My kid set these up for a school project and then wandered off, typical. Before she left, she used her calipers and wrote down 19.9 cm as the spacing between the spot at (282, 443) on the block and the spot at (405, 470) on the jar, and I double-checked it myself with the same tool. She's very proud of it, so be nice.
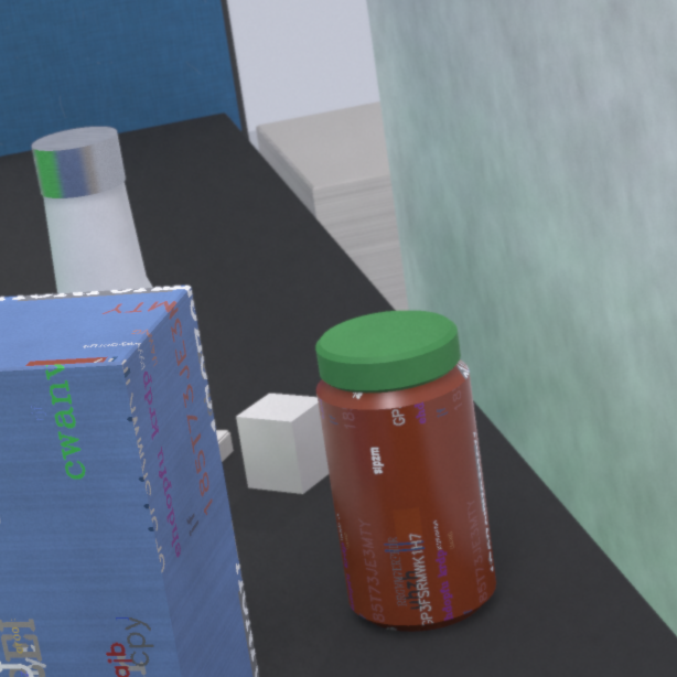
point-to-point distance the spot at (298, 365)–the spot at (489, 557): 36.4 cm
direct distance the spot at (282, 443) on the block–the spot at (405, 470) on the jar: 19.9 cm
